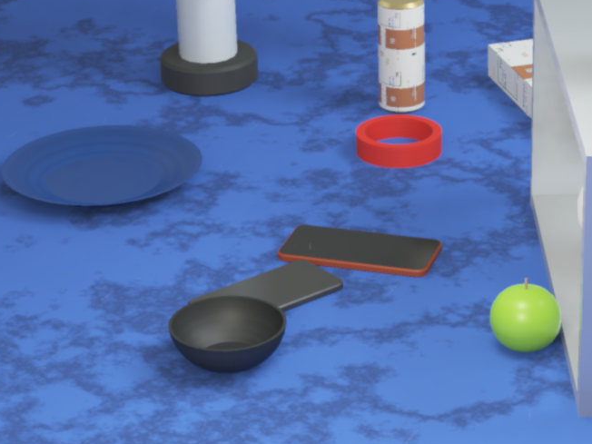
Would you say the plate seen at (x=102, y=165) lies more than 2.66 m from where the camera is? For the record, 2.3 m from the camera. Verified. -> No
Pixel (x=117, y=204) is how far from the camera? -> 2.2 m
